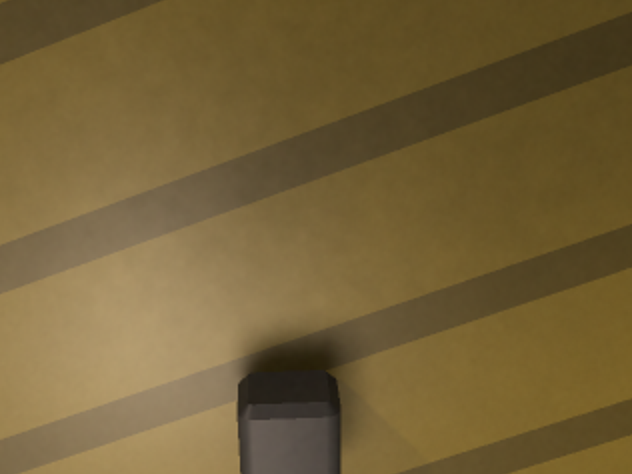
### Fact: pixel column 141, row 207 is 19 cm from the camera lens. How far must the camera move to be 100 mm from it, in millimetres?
90 mm

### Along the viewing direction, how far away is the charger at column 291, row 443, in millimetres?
192 mm

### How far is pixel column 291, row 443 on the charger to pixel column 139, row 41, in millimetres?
92 mm

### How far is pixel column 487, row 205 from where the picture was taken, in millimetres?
194 mm

